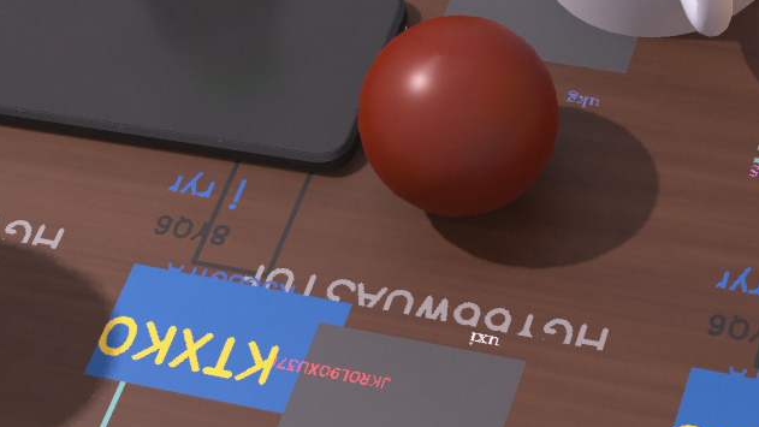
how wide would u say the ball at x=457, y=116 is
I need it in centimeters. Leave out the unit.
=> 5.5
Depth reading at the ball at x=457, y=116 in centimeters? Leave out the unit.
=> 71.2
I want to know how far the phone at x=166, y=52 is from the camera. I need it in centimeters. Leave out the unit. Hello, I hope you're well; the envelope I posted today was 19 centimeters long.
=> 79.6
